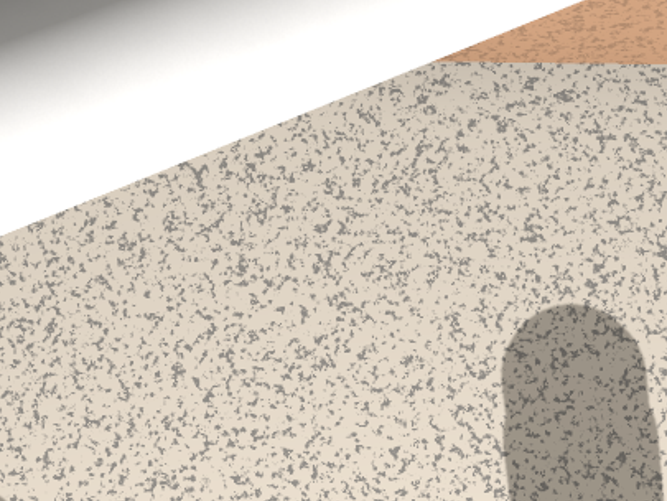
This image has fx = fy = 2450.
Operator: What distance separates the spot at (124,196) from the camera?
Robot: 122.3 cm
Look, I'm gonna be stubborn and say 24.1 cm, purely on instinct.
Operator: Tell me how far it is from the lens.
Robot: 122.3 cm
